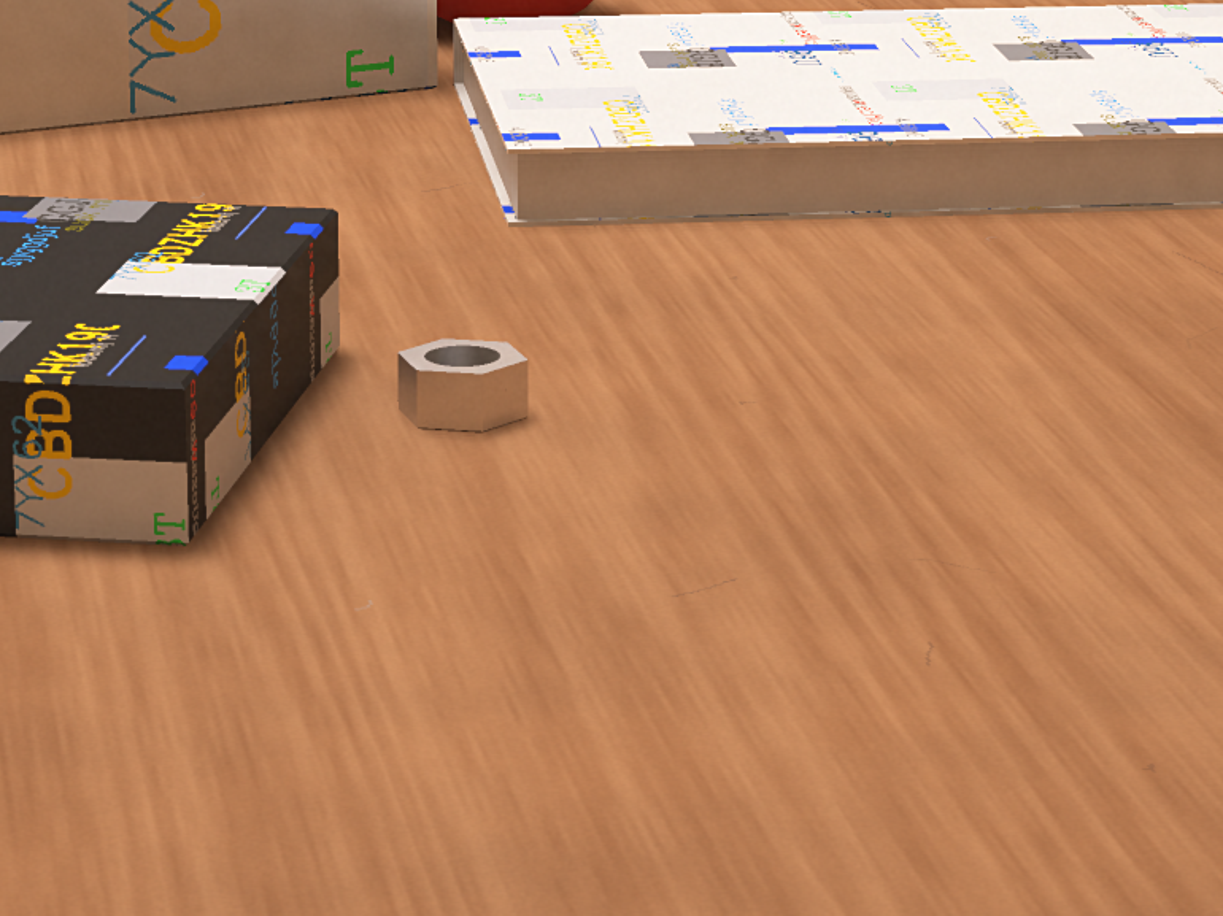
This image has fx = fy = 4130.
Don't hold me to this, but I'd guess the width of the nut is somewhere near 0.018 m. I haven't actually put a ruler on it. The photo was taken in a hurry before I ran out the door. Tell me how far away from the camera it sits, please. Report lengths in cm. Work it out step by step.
Physical span ≈ 2.1 cm
Opposite edges: (399, 385), (526, 385)
Span in pixels = 526 - 399 = 127 px
Distance from the camera = focal length * physical span / span in pixels = 4130 * 2.1 / 127 = 68.3 cm
